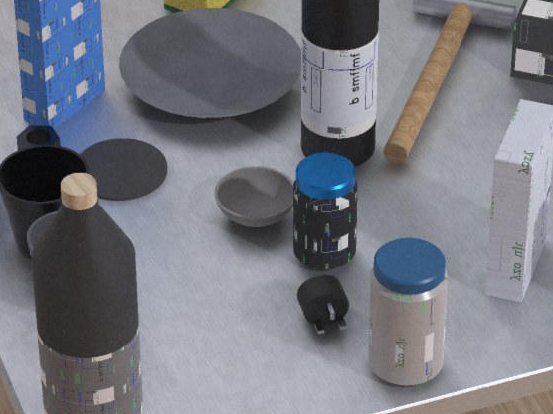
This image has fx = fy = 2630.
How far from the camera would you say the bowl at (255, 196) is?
2.63 m
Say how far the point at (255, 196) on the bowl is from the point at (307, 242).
0.12 m
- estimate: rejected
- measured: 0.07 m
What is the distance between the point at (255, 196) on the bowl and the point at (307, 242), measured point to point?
0.07 m
